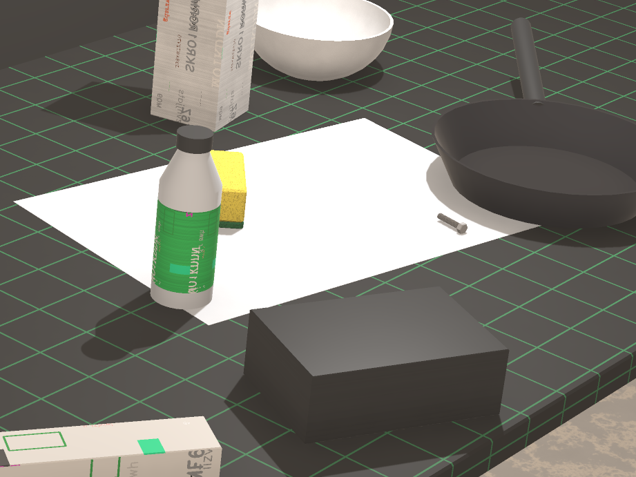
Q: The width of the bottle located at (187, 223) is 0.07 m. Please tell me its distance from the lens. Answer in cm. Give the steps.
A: Real size: about 7.0 cm (your figure)
Opposite edges: (157, 214), (219, 219)
Size in pixels = sqrt((219 - 157)^2 + (219 - 214)^2) = 62 px
Focal length: about 2260 px
Depth = focal length * real size / size in pixels = 2260 * 7.0 / 62 = 255.2 cm
